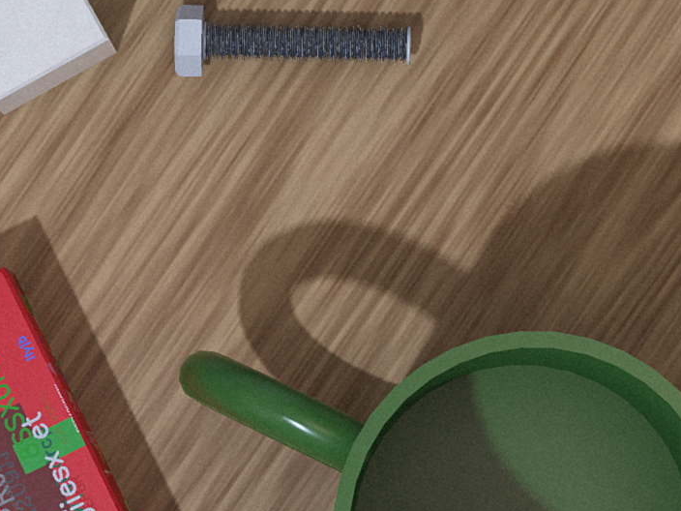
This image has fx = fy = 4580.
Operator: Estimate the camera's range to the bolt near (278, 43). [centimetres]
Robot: 91.9
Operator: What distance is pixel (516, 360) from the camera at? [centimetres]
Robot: 89.4
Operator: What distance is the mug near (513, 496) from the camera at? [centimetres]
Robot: 91.8
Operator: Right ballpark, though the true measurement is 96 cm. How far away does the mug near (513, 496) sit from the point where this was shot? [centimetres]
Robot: 96
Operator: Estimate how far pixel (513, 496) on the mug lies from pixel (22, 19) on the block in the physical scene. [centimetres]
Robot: 14.3
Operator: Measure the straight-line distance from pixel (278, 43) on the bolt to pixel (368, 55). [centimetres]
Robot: 1.9
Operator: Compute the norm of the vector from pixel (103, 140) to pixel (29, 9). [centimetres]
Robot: 3.9
